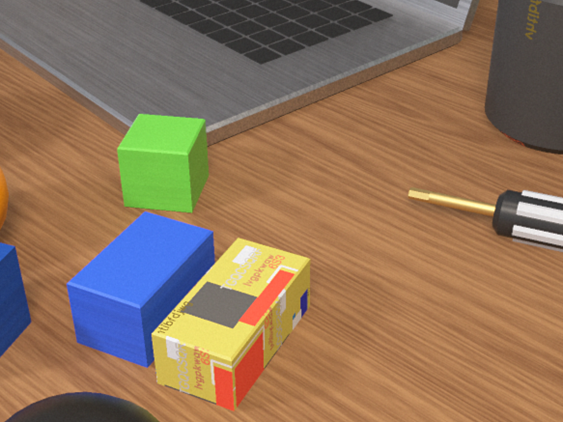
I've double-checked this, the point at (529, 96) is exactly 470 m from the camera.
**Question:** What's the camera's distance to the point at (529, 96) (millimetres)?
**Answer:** I think there's been a mix-up: it looks like 472 mm, not 470 m.

